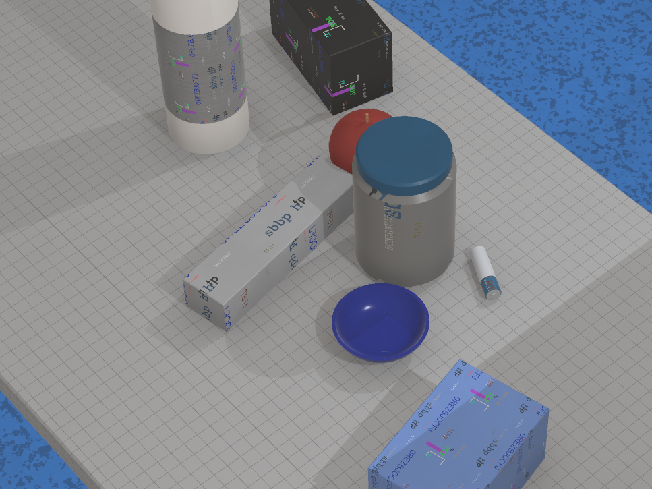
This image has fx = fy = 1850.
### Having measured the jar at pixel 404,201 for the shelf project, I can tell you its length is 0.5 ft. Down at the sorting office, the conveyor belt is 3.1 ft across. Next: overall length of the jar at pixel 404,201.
0.5 ft.

